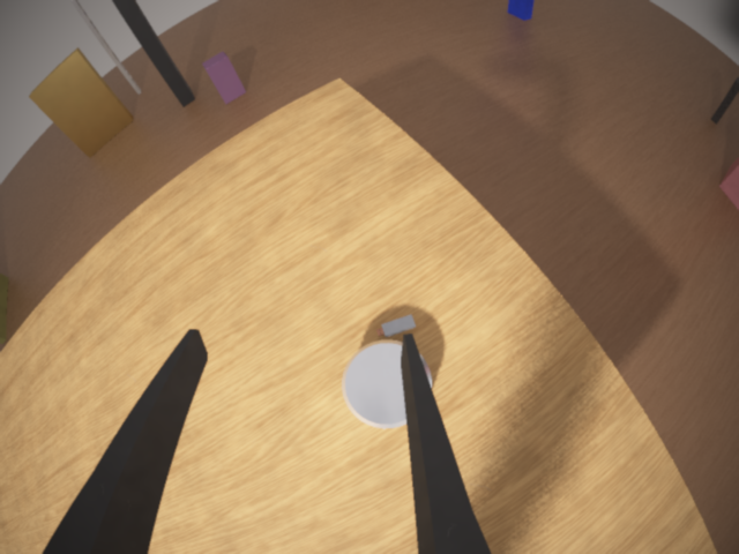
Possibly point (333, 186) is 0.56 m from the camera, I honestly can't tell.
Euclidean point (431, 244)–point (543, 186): 1.075 m.
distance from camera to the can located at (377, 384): 0.303 m.
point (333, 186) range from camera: 0.442 m.
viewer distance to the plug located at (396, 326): 0.351 m.
